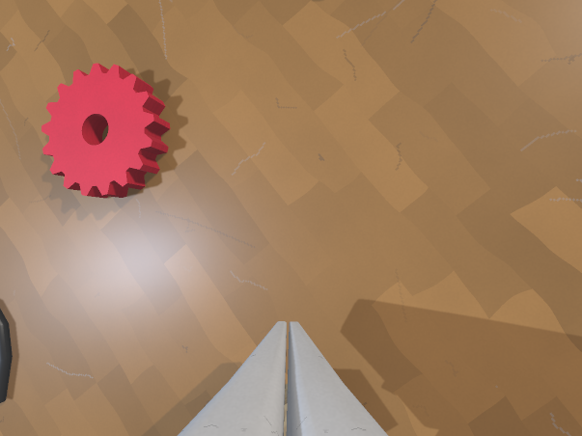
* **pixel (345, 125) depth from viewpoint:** 0.12 m
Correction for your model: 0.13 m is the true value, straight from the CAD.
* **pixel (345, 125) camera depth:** 0.13 m
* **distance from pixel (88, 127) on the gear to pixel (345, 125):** 0.12 m
